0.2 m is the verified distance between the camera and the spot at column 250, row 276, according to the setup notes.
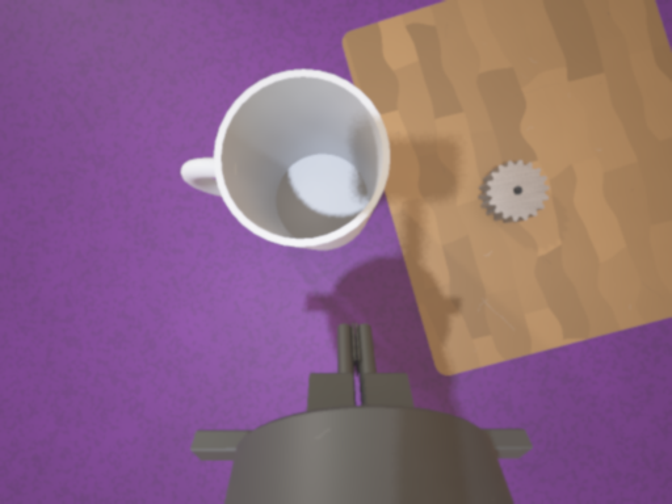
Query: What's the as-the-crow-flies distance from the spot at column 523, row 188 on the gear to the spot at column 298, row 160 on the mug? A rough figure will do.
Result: Straight line: 0.14 m.
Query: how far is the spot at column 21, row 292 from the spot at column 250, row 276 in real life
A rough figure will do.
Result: It comes to 0.17 m.
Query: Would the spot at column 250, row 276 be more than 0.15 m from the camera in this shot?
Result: yes
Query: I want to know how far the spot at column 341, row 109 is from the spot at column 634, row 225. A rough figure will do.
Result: Straight line: 0.21 m.
